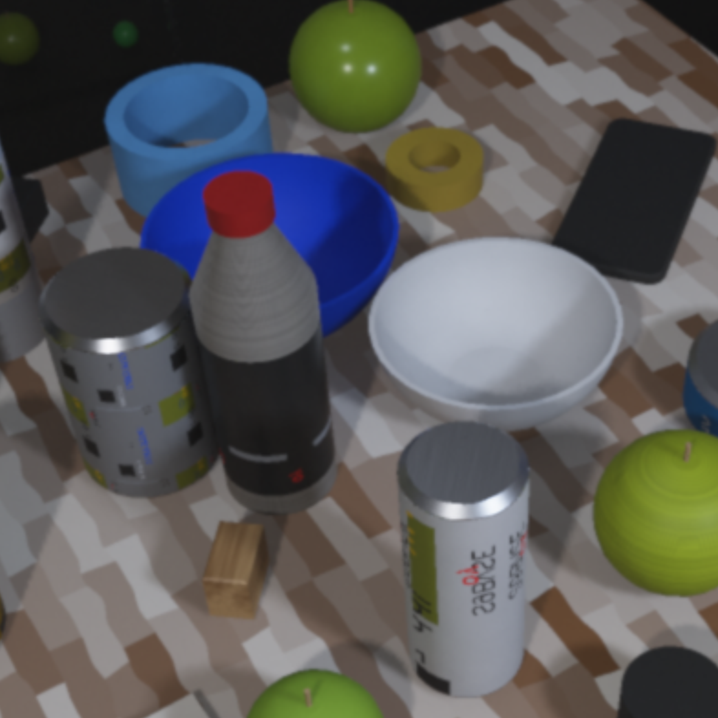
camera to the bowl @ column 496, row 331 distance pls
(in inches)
32.7 inches.
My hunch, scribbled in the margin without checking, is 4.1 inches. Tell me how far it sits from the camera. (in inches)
32.7 inches.
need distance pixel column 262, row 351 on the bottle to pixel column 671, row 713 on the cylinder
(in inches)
9.5 inches.
